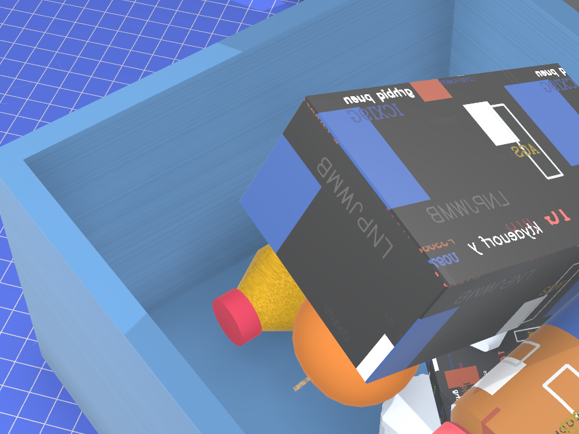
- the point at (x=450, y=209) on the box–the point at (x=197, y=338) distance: 0.28 m
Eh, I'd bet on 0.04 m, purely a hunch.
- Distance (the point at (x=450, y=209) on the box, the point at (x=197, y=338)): 0.28 m
